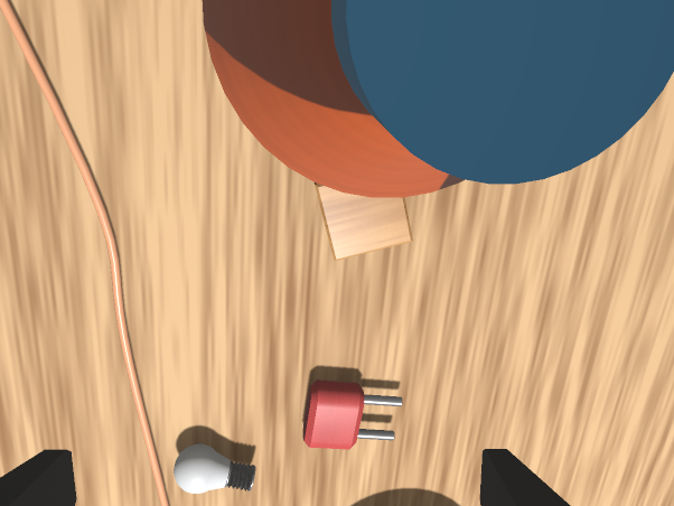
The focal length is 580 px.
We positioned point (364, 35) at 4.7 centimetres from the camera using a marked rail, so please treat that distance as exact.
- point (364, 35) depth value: 4.7 centimetres
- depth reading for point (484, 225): 24.3 centimetres
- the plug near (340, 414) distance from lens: 25.3 centimetres
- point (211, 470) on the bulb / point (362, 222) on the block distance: 13.4 centimetres
